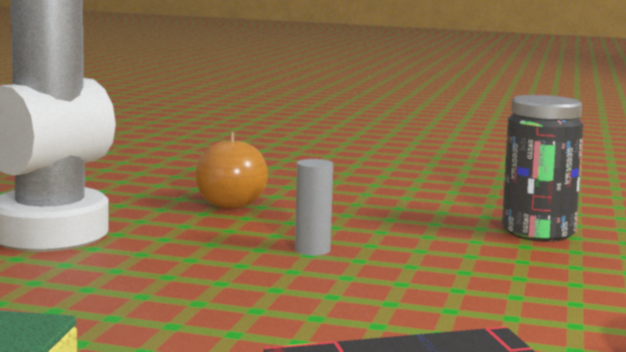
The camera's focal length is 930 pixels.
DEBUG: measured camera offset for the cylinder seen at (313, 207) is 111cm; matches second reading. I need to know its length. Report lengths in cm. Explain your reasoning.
Depth: about 111.0 cm (given)
Opposite edges: (312, 255), (315, 160)
Size in the image = sqrt((315 - 312)^2 + (255 - 160)^2) = 95 px
Physical size = depth * size in the image / focal length = 111.0 * 95 / 930 = 11.3 cm
